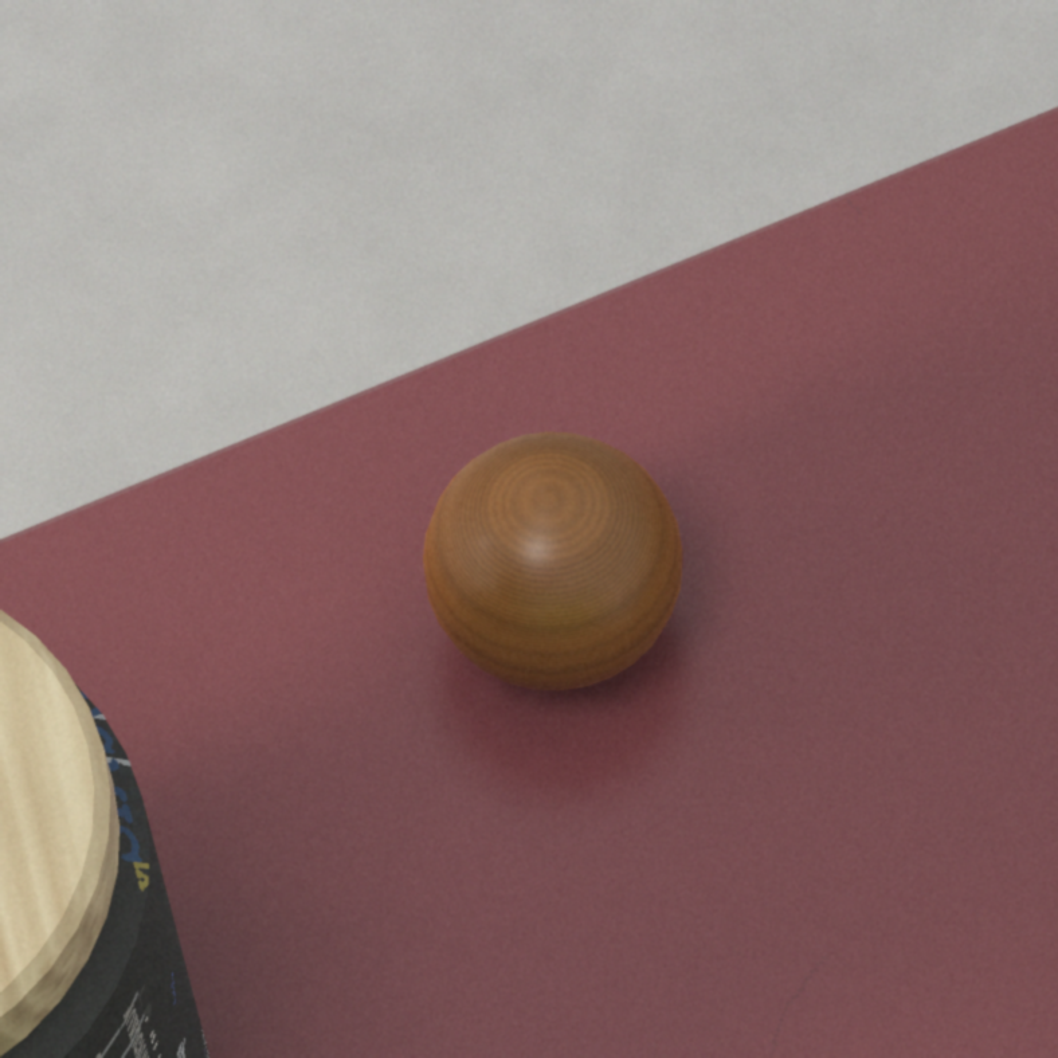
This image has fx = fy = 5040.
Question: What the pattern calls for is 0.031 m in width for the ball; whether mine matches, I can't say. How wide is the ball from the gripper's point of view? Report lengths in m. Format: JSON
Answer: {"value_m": 0.042}

